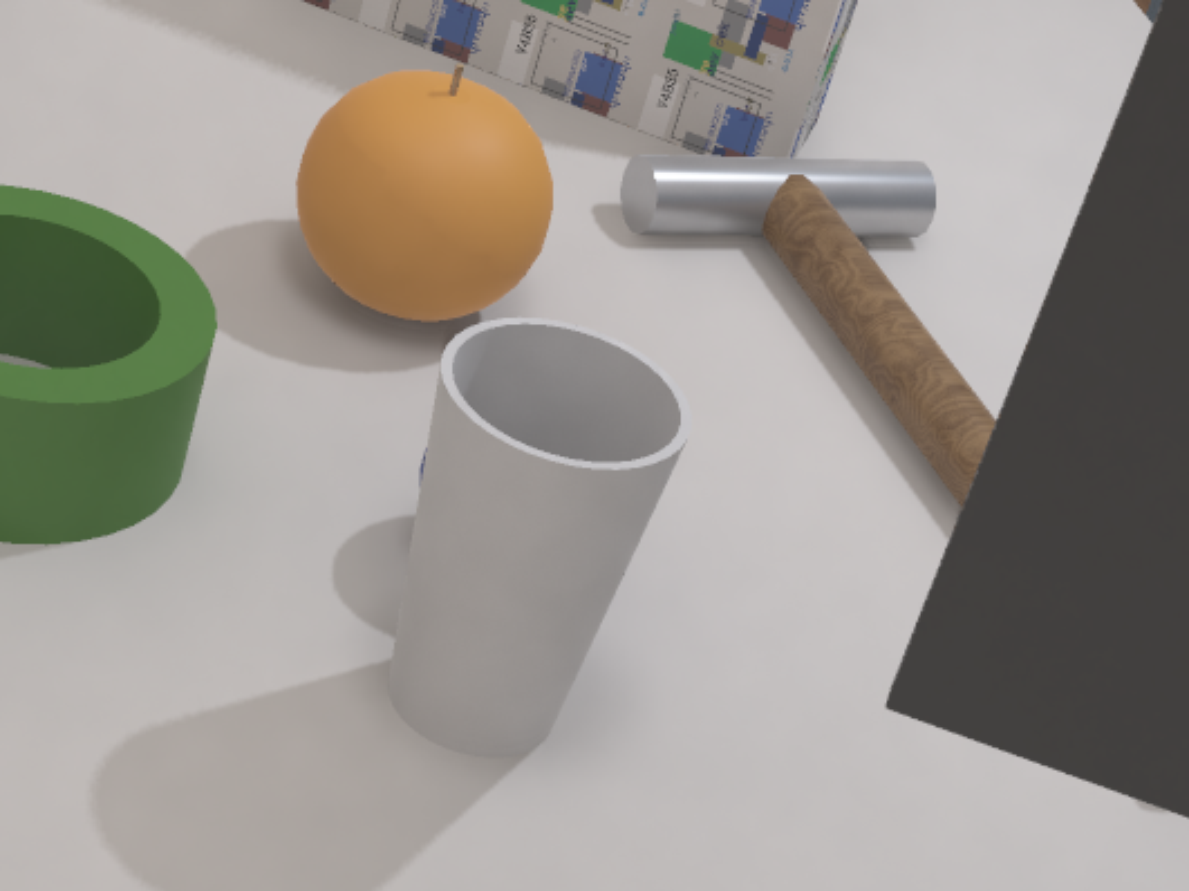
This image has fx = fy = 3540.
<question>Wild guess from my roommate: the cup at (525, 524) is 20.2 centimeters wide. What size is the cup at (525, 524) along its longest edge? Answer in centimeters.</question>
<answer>11.7 centimeters</answer>
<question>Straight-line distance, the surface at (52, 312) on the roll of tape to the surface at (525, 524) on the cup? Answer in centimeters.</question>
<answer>20.6 centimeters</answer>
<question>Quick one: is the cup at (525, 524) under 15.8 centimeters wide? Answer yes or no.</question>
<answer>yes</answer>
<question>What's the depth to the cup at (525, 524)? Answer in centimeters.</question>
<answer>89.6 centimeters</answer>
